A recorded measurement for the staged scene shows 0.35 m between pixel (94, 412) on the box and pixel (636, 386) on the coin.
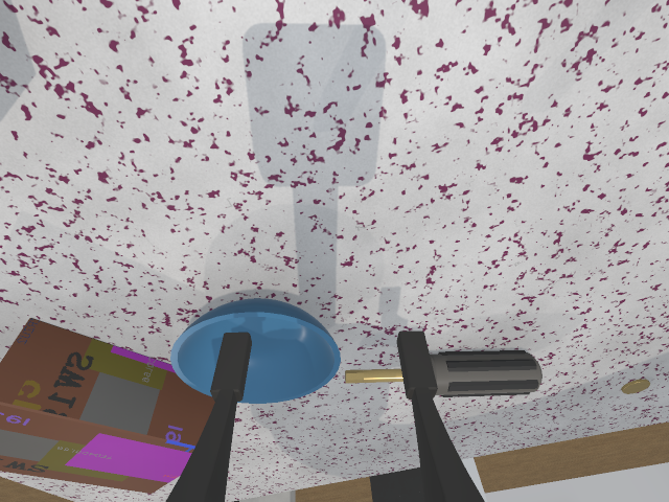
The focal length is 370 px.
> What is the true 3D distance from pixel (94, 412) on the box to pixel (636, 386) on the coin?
0.35 m
